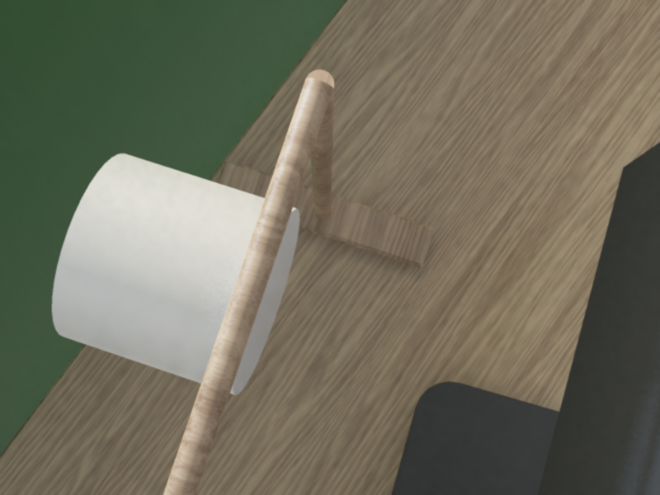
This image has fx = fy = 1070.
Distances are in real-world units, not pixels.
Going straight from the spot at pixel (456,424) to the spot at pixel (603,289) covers 6.4 in.
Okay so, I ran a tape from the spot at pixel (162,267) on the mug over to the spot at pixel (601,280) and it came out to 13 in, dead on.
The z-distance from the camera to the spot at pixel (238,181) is 31.1 in.
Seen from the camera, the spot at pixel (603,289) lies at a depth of 26.4 in.
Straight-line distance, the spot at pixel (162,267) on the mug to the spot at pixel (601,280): 13 in.
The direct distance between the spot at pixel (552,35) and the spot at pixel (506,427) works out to 11.8 in.
